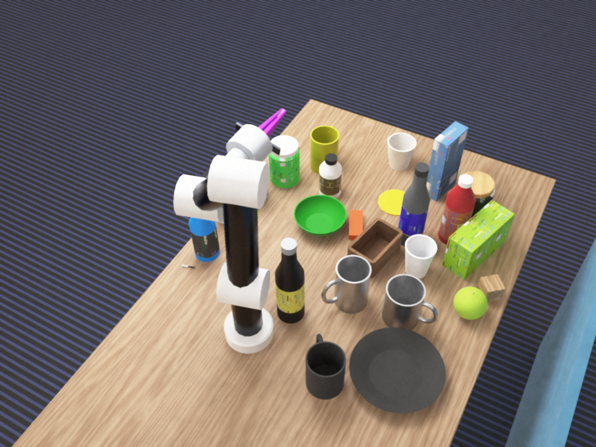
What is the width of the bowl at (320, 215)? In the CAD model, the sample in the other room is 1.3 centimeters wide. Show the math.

Depth ≈ 154.8 cm
Opposite edges: (293, 215), (346, 215)
Size in the image = 346 - 293 = 53 px
Focal length ≈ 640 px
Physical size = depth * size in the image / focal length = 154.8 * 53 / 640 = 12.8 cm
